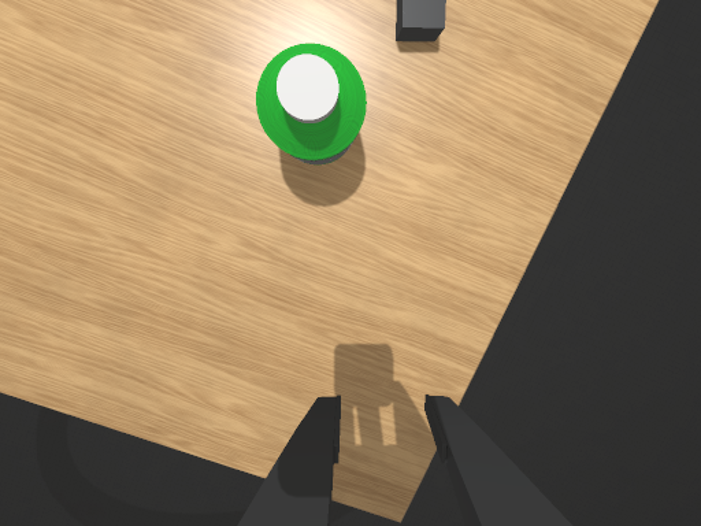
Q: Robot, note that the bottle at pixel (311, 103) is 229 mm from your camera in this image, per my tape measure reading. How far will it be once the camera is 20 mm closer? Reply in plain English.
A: It works out to 209 mm.
